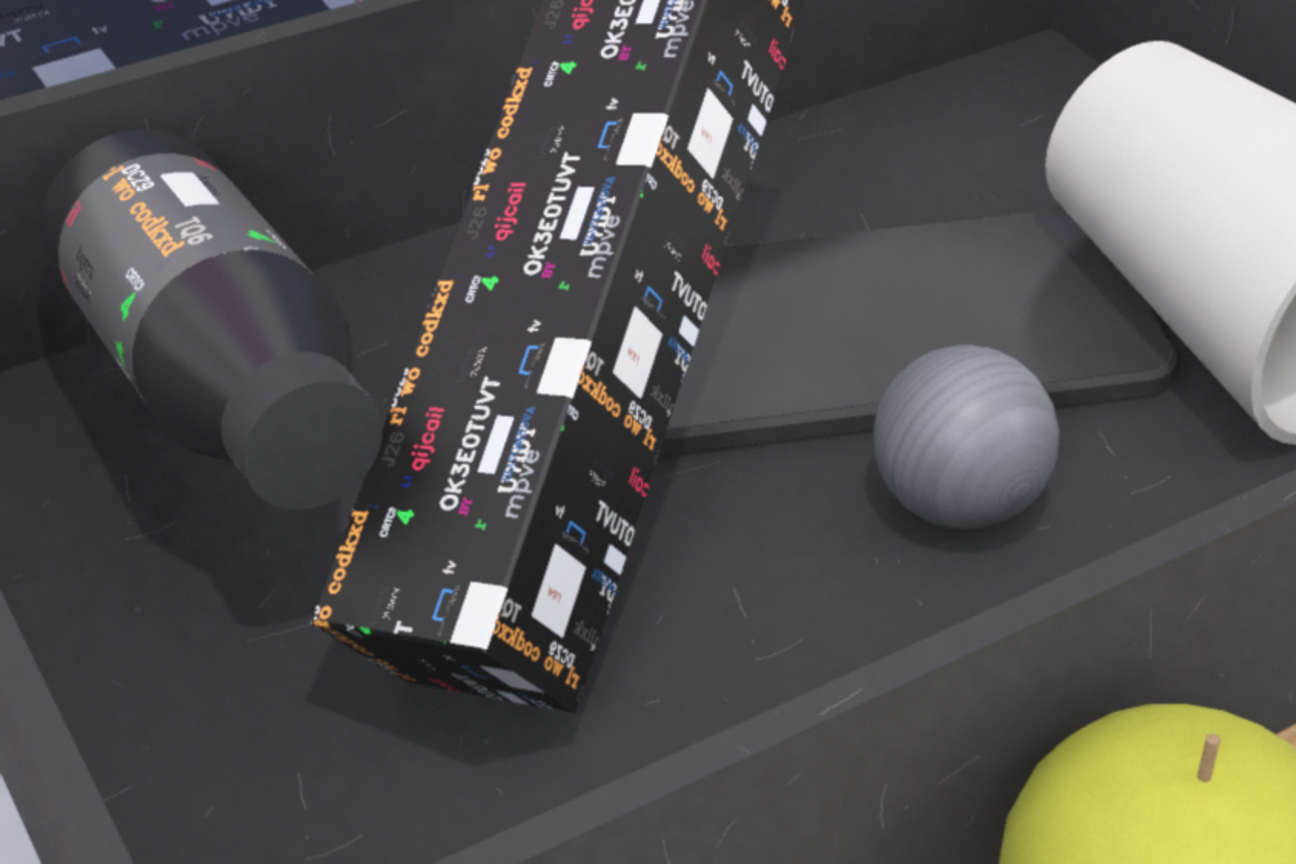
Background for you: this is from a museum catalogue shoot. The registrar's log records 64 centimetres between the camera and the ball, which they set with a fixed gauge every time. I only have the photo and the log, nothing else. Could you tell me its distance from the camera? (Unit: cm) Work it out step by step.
Distance = 64.0 cm (from the question)
There's nothing to calculate: the depth is 64.0 cm.
